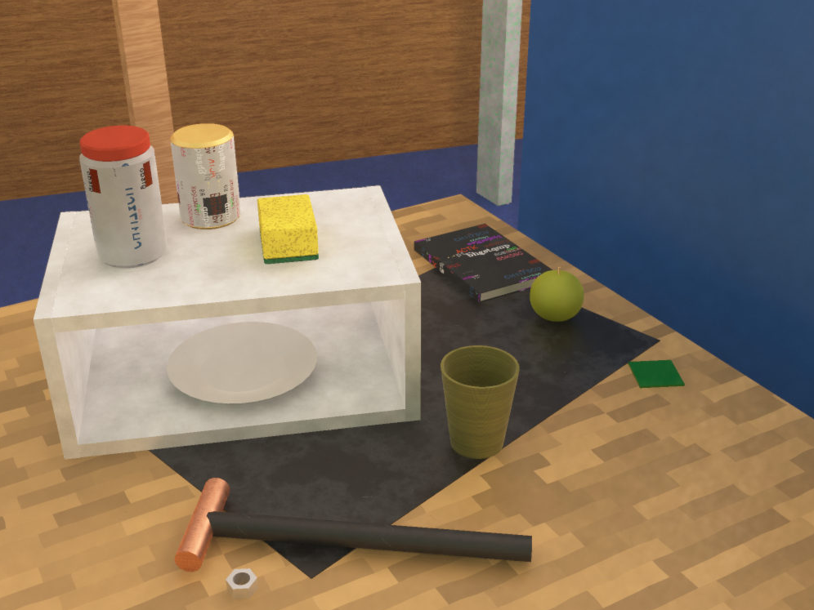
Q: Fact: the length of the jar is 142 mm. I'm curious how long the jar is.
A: 142 mm
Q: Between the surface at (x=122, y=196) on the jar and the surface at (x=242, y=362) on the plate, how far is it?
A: about 250 mm
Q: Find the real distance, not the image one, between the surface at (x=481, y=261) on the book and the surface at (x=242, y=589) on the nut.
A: about 640 mm
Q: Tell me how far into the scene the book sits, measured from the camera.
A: about 1351 mm
